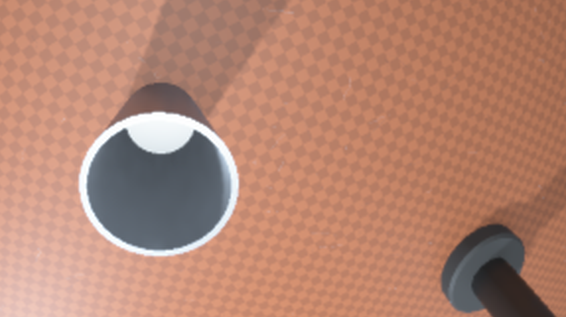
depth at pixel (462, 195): 38.2 cm
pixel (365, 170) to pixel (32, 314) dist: 29.7 cm
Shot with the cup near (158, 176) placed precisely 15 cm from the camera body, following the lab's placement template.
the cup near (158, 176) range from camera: 15 cm
